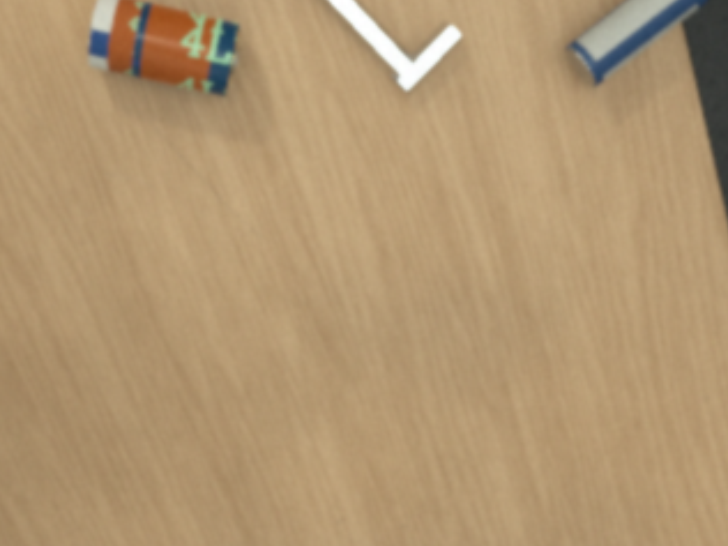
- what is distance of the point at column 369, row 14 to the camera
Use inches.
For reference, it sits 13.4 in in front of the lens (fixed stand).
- 13.4 in.
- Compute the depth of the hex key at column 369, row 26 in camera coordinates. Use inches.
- Around 13.3 in.
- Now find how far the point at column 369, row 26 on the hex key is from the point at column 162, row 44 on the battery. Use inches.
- Around 3 in.
